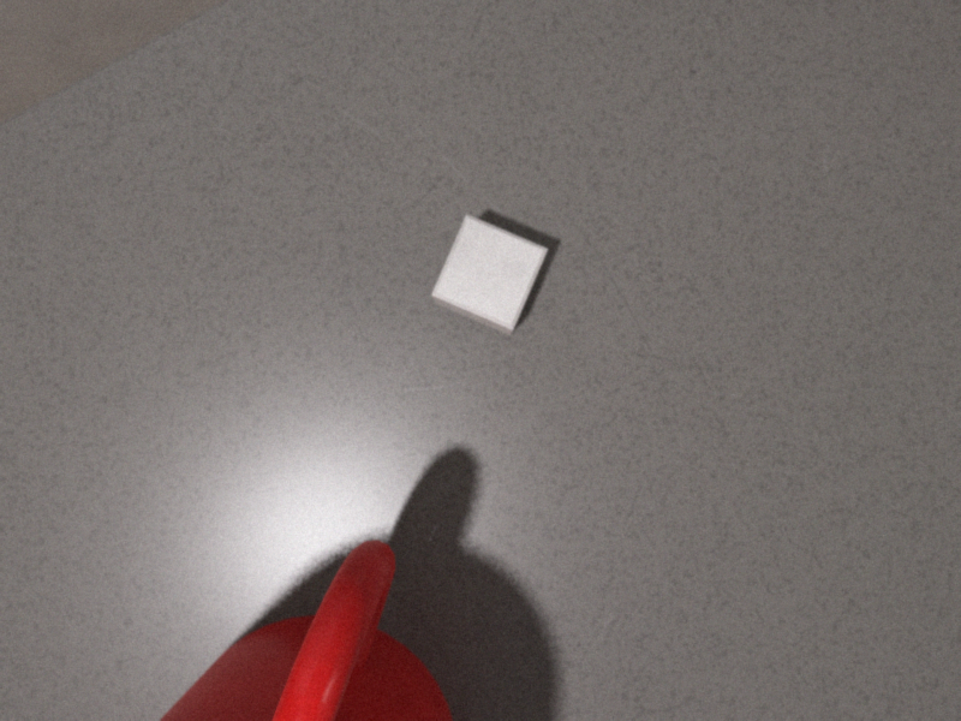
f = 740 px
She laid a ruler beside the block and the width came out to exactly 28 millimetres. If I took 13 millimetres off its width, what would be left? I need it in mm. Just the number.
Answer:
15
